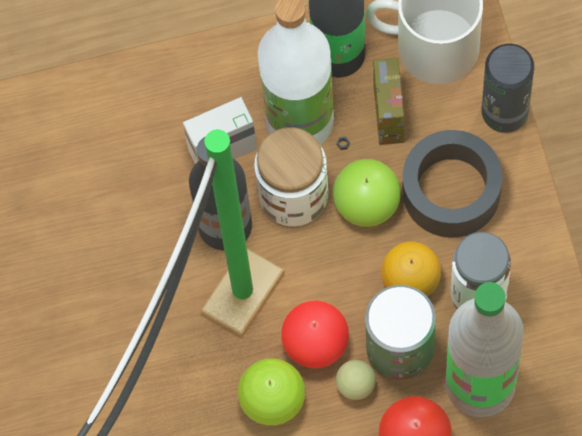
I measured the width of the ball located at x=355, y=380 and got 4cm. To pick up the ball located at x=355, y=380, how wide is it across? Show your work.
True span = 4.0 cm, as given
No estimate is needed, so the answer is 4.0 cm.
